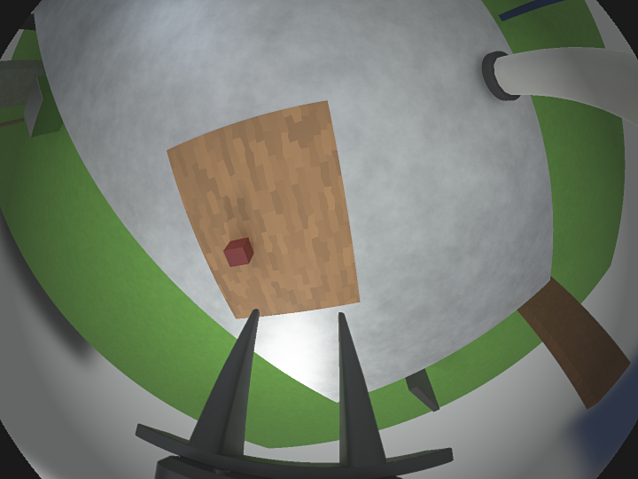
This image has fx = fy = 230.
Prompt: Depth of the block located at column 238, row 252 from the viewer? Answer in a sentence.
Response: The depth of the block located at column 238, row 252 is 12.8 in.

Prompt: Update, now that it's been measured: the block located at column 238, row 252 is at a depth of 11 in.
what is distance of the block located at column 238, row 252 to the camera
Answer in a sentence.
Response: The depth of the block located at column 238, row 252 is 11 in.

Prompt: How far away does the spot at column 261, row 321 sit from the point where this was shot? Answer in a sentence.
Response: The depth of the spot at column 261, row 321 is 14.8 in.

